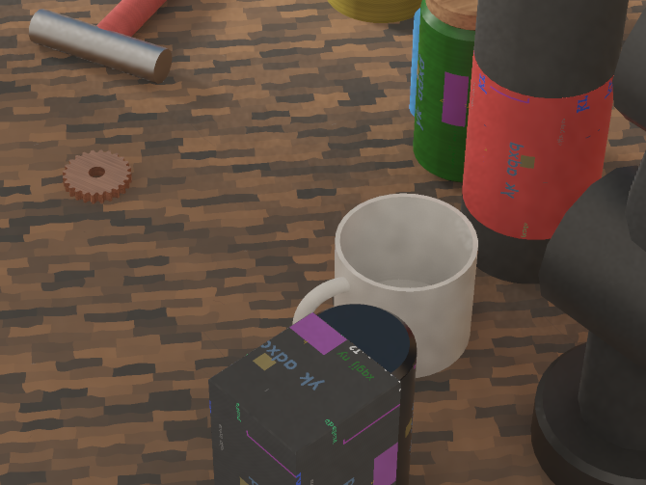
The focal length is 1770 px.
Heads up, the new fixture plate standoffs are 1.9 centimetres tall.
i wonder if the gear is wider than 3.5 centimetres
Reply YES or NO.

YES

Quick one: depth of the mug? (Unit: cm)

114.7

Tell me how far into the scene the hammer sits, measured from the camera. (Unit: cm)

134.2

